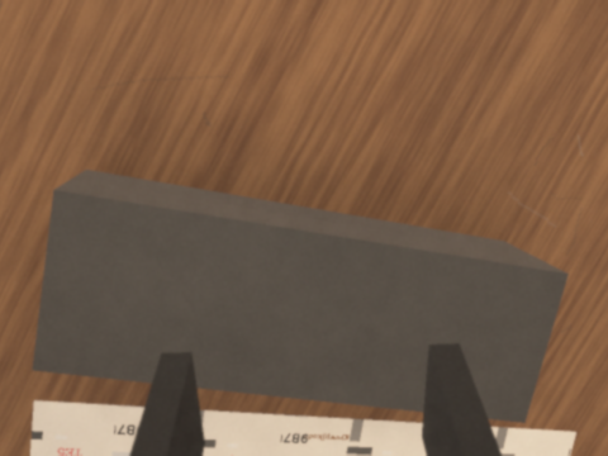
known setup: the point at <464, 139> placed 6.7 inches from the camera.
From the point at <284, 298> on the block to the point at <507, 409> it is 2.6 inches.
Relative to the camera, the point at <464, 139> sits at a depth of 6.7 inches.
